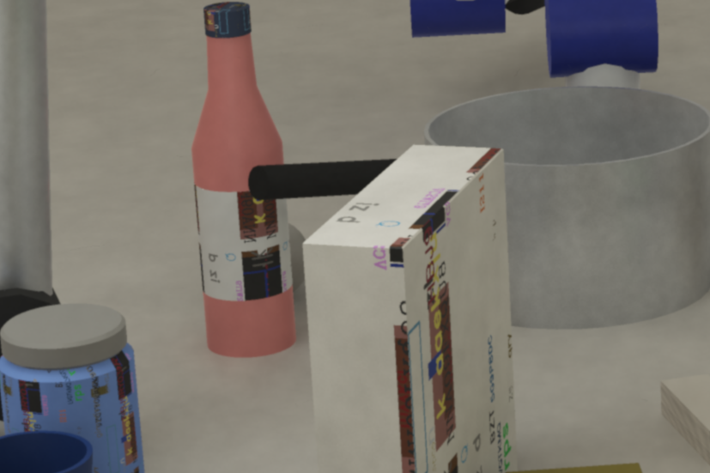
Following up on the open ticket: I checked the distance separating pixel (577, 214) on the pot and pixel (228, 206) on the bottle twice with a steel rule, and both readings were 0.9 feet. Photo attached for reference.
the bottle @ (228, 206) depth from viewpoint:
6.8 feet
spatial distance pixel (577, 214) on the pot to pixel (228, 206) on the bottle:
0.9 feet
